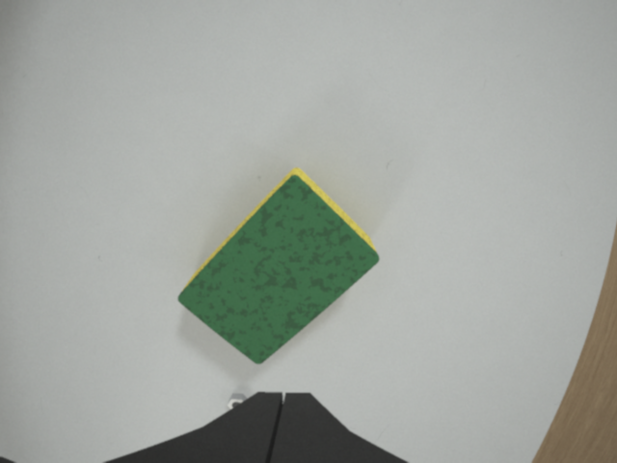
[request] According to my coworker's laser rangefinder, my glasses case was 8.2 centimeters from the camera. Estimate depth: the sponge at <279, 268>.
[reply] 18.3 centimeters
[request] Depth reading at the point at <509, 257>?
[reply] 21.6 centimeters
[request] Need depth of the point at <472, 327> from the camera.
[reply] 23.1 centimeters
